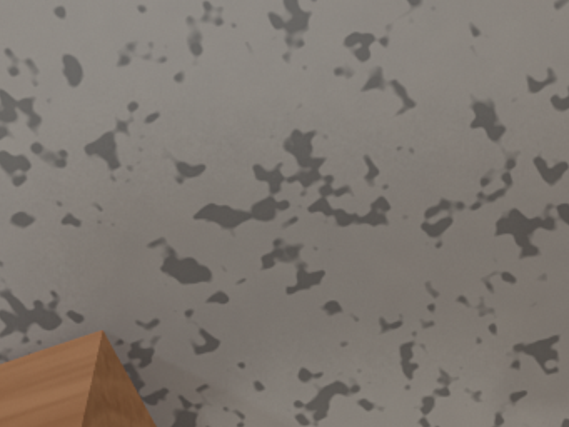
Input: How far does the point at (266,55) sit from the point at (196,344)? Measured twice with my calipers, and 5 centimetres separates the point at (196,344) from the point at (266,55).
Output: 5 centimetres
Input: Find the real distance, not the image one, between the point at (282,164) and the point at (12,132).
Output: around 4 centimetres
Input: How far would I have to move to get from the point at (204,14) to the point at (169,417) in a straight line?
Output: around 7 centimetres
